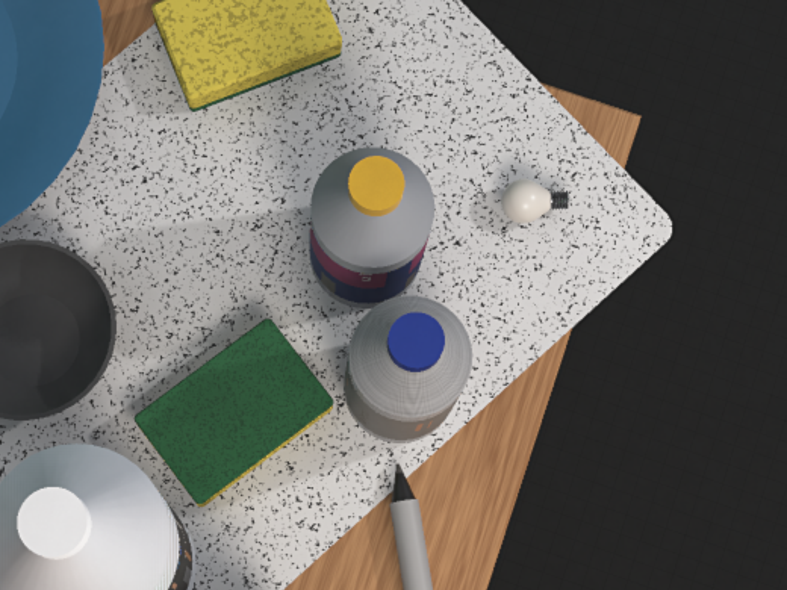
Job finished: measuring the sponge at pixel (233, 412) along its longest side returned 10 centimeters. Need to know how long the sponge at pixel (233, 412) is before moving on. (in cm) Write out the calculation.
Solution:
True size ≈ 10.0 cm (given)
Answer: 10.0 cm
